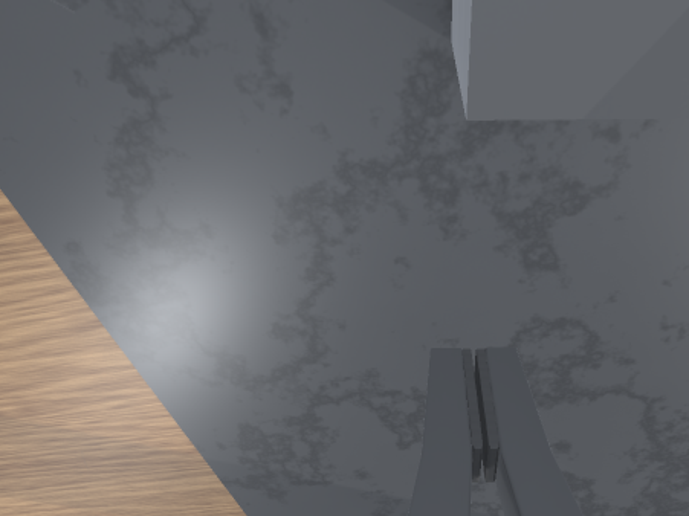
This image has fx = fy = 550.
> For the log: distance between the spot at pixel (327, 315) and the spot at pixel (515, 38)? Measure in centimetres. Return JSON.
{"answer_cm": 14}
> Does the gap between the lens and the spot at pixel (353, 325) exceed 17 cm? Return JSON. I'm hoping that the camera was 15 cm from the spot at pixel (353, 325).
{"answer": true}
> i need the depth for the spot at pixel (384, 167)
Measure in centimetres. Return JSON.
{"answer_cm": 17}
